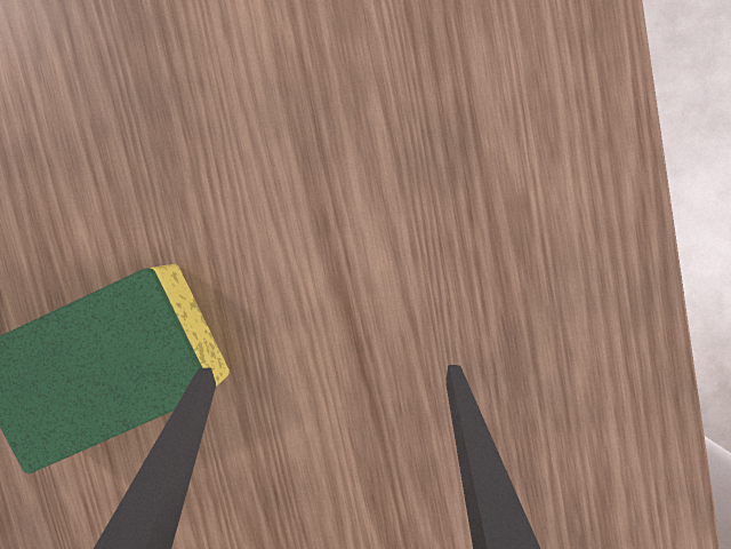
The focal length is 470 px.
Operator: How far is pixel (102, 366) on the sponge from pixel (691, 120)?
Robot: 108.5 centimeters
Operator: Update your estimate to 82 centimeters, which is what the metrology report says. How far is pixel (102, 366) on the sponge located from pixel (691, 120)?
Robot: 82 centimeters
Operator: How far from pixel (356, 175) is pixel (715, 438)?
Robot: 84.2 centimeters
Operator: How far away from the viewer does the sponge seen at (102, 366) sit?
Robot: 15.5 centimeters
